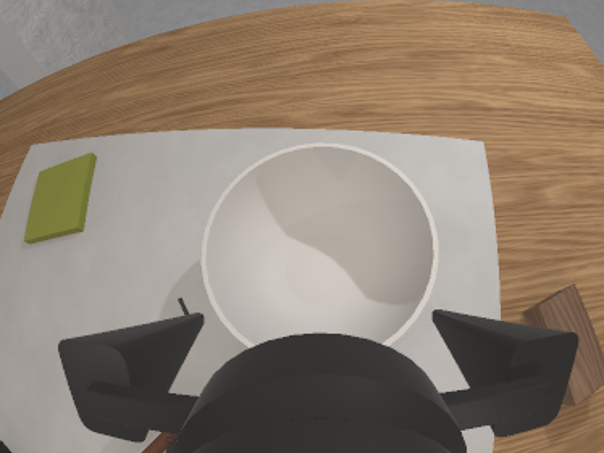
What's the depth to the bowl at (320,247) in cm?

approx. 24 centimeters

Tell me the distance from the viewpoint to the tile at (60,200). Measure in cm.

approx. 28.6 centimeters

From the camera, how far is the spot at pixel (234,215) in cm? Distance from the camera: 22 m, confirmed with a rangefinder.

That 22 m doesn't fit this picture. I'd estimate 21.8 centimeters.

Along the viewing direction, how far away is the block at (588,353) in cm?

approx. 16 centimeters

